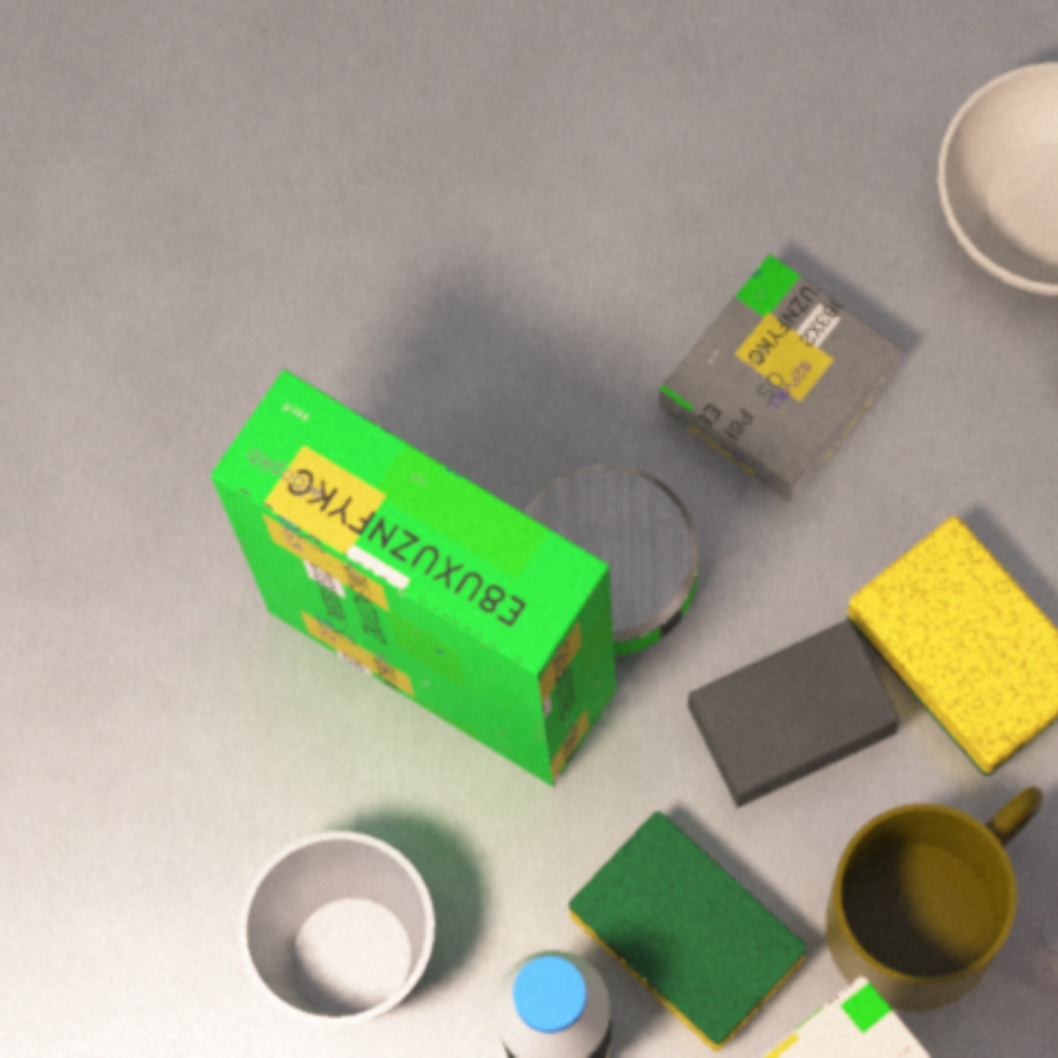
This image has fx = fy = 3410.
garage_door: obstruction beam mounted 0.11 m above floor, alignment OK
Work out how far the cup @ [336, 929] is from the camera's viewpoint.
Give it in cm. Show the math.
True size ≈ 8.3 cm
Edge pixels: (267, 997), (404, 860)
Size in the image = √((404 - 267)² + (997 - 860)²) = 194 px
Distance from the camera = focal length · true size / size in the image = 3410 · 8.3 / 194 = 145.9 cm
